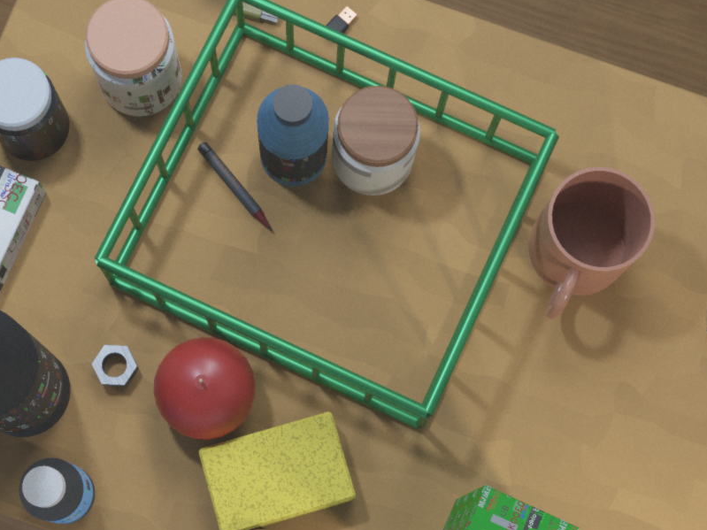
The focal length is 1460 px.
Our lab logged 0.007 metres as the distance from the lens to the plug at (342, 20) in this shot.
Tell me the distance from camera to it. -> I think there's been a mix-up: it looks like 1.269 metres, not 0.007 metres.
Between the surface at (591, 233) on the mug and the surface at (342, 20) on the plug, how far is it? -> 0.283 metres
